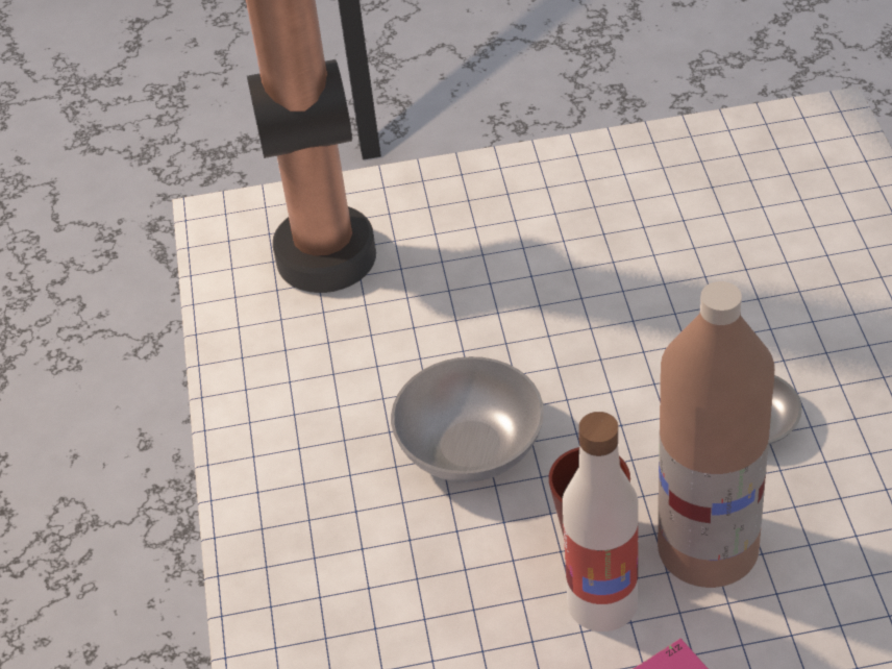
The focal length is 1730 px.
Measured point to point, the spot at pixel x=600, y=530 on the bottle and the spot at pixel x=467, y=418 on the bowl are 0.3m apart.
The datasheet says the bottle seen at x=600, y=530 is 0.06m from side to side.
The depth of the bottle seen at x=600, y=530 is 1.41m.
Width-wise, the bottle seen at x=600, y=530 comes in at 0.06m.
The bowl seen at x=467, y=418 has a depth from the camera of 1.69m.
